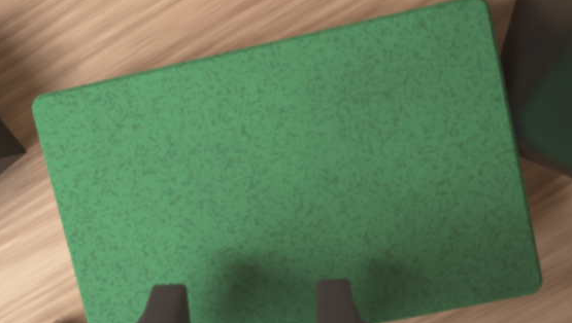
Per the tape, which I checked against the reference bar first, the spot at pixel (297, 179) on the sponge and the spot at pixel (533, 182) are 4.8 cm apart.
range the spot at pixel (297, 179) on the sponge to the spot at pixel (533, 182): 4.8 cm
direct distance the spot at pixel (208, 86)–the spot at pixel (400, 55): 3.2 cm
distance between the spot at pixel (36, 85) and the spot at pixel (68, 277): 3.9 cm
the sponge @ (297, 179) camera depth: 10.1 cm
